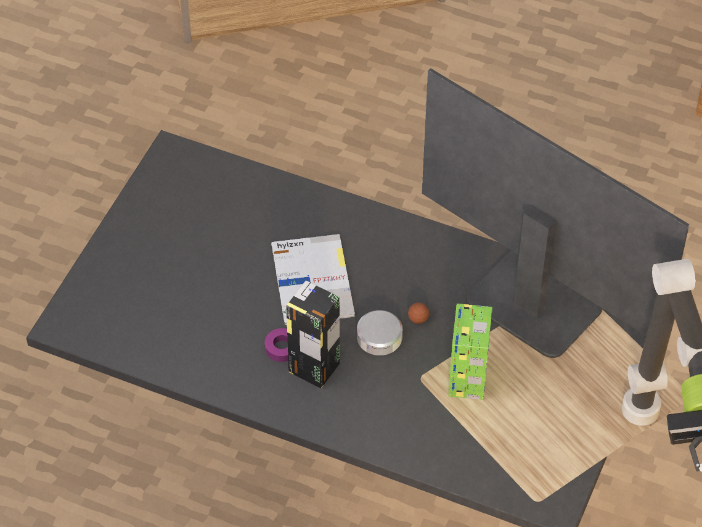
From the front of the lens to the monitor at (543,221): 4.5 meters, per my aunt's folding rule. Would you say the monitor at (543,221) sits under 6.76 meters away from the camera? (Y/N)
Y
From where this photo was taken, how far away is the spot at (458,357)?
4.51 meters from the camera.
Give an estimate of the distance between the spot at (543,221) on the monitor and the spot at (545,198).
Straight line: 0.06 meters.
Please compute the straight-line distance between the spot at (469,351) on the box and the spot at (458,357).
It comes to 0.04 meters.
